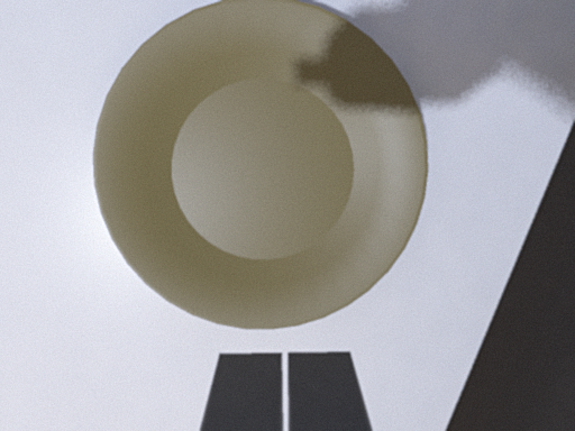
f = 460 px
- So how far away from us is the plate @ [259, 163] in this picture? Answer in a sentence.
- The camera is separated from the plate @ [259, 163] by 13.4 in.
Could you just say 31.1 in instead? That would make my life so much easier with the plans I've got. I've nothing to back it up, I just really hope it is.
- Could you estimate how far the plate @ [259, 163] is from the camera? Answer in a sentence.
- The range from the camera to the plate @ [259, 163] is 13.4 in.
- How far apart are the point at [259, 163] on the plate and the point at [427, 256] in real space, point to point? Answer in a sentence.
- Measured in 3D, the distance from the point at [259, 163] on the plate to the point at [427, 256] is 6 in.
